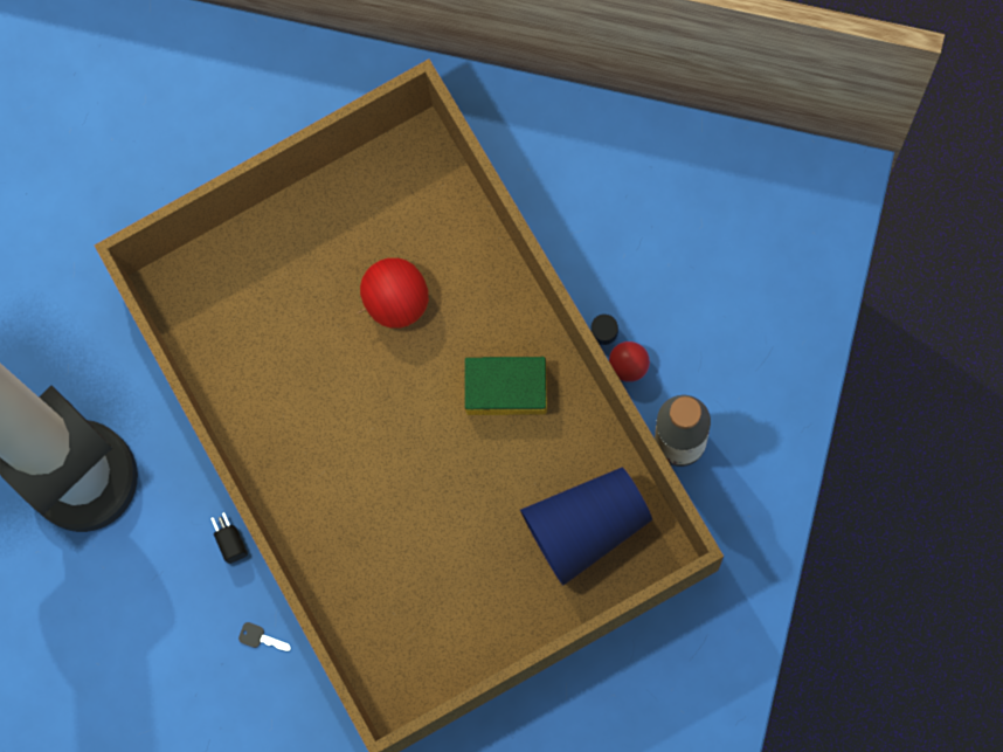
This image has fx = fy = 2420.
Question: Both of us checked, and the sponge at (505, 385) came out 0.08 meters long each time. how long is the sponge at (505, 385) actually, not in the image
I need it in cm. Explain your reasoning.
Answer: Actual size ≈ 8.0 cm (your figure)
So the length is 8.0 cm.
